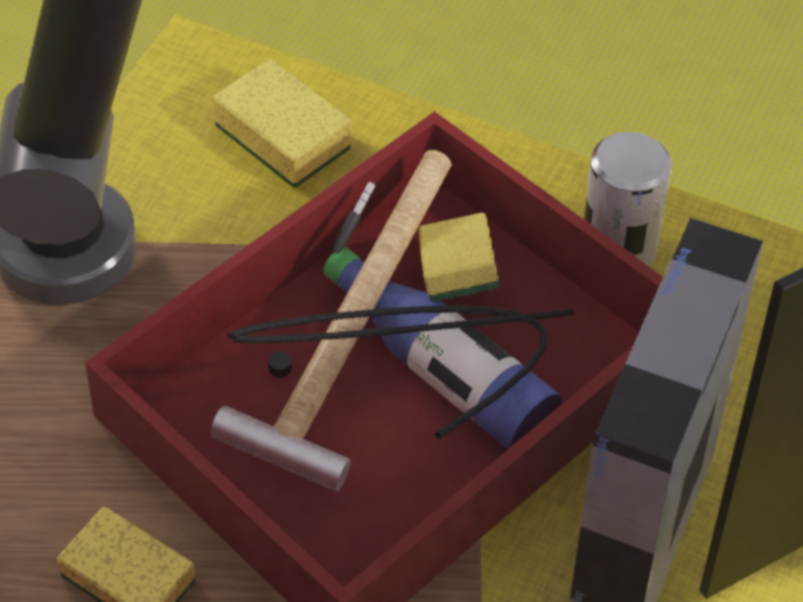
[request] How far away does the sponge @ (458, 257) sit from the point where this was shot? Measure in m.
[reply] Looks like 1.67 meters.
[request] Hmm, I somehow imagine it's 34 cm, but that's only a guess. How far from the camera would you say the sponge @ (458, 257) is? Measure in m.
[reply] It's about 1.67 meters away.
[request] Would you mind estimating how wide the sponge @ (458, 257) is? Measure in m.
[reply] Around 0.06 meters across.
